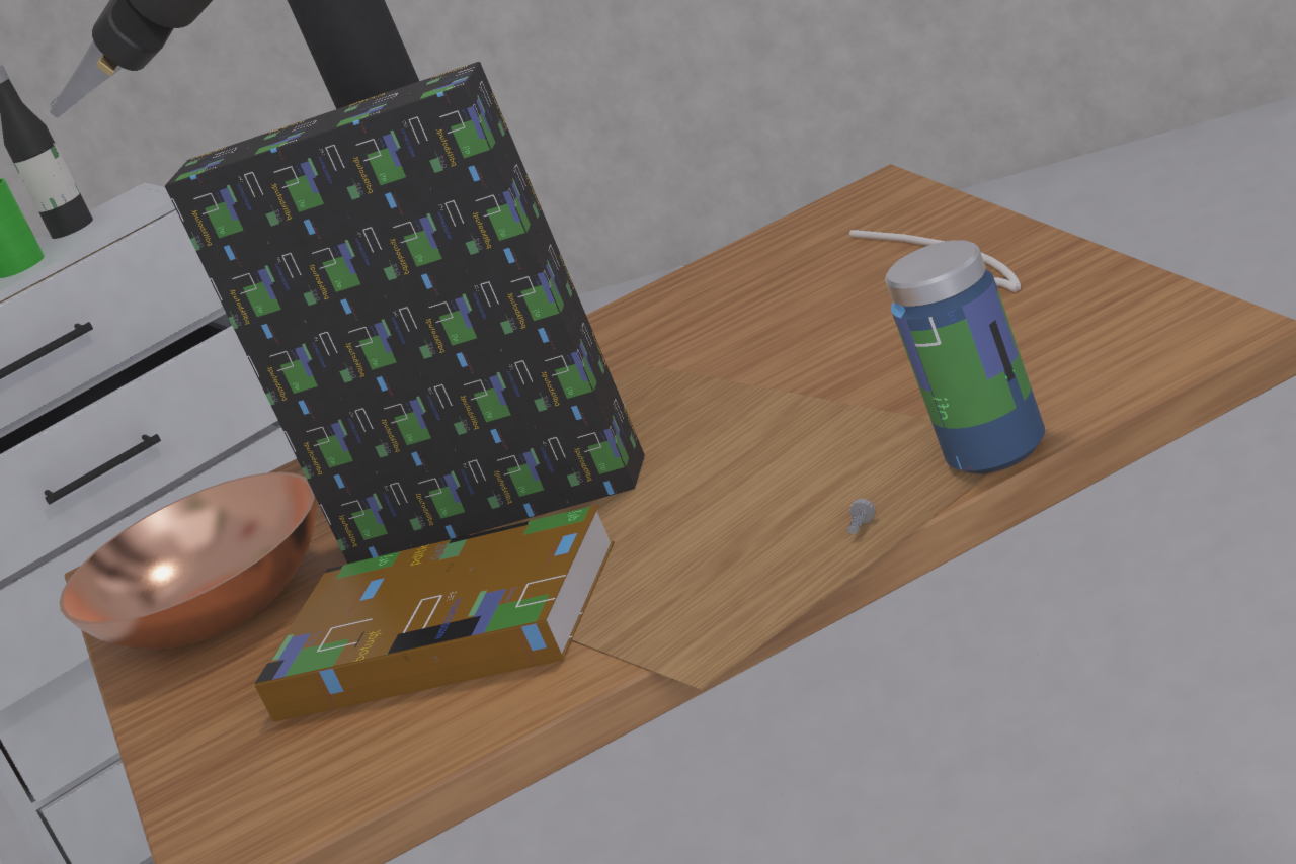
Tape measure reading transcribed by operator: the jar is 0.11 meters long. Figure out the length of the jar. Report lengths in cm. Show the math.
True size = 11.0 cm, as given
So the length is 11.0 cm.
